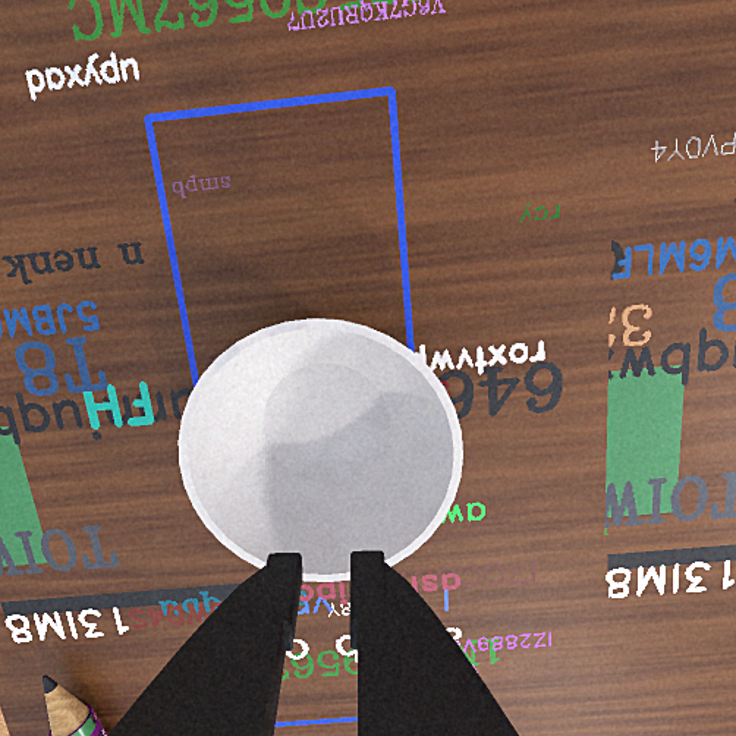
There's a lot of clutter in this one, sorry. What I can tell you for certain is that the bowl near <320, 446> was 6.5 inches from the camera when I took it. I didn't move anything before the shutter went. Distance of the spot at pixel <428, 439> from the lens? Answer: 6 inches from the camera.
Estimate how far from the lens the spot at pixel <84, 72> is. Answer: It's 5.5 inches away.
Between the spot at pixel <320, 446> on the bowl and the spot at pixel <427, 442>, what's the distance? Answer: It comes to 1.3 inches.
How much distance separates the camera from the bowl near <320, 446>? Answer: No need to estimate: it's 6.5 inches.
